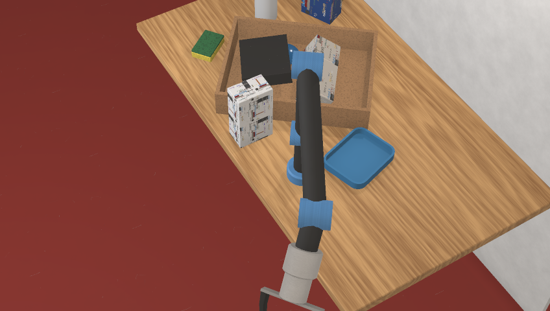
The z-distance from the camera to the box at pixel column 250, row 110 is 2.06 meters.
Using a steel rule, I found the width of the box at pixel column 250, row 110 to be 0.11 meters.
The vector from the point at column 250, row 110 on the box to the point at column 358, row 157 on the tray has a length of 0.3 meters.
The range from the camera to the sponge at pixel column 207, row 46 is 2.35 meters.
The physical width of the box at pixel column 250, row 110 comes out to 0.11 meters.
